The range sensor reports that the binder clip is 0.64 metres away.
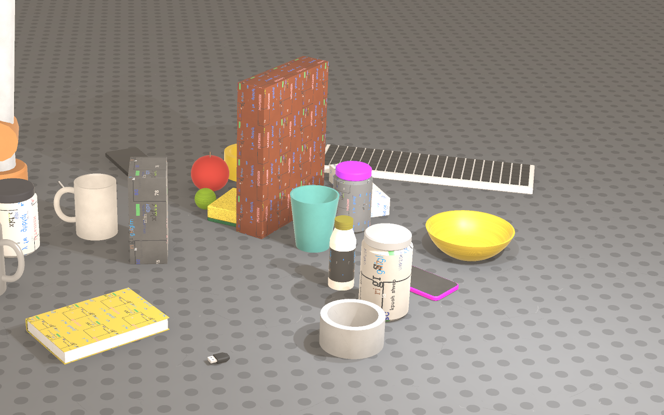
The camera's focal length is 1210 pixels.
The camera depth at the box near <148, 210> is 2 metres.
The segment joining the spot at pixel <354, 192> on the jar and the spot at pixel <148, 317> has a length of 0.5 metres.
